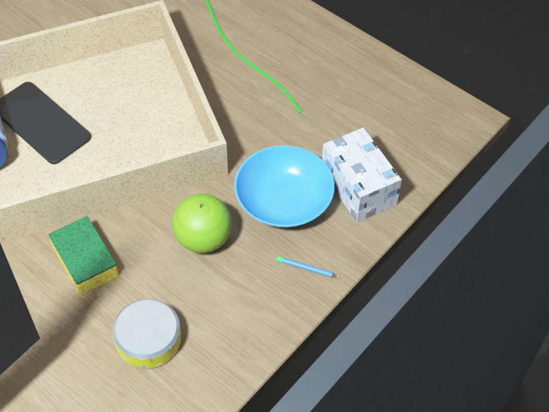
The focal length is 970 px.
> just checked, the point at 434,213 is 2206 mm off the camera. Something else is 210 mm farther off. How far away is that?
2416 mm
